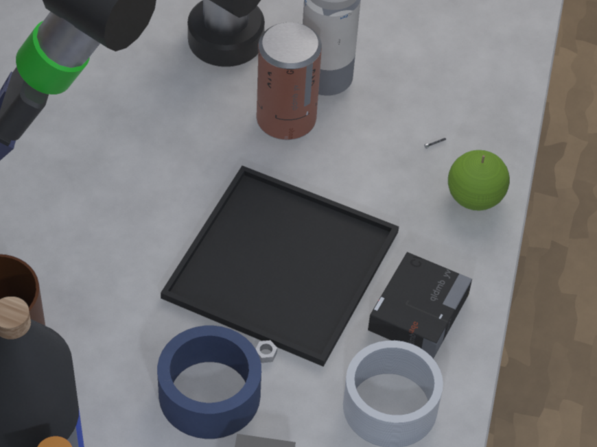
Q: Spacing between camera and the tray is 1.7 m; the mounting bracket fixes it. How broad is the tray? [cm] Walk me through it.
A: Depth ≈ 170.0 cm, as given
Edge pixels: (201, 229), (362, 297)
Apparent span = √((362 − 201)² + (297 − 229)²) = 175 px
Focal length ≈ 1660 px
Physical span = depth × apparent span ÷ focal length = 170.0 × 175 ÷ 1660 = 17.9 cm
